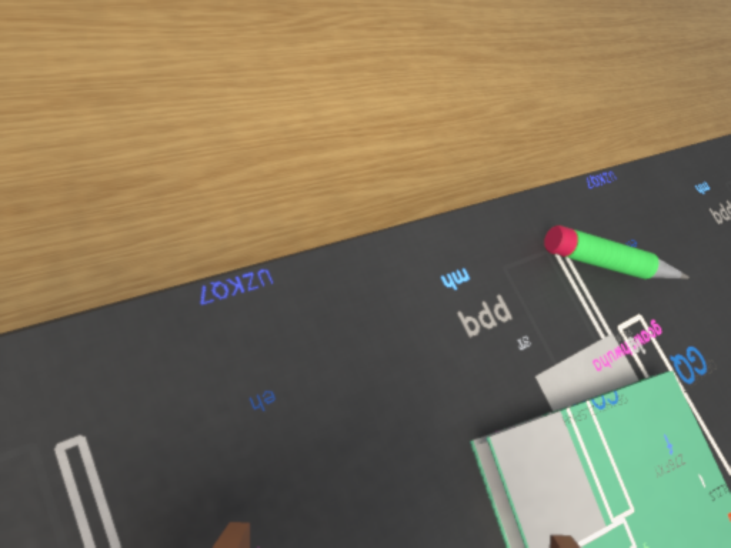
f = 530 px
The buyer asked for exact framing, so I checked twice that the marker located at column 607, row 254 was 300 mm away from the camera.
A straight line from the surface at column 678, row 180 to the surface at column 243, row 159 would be 965 mm long.
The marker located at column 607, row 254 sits 300 mm from the camera.
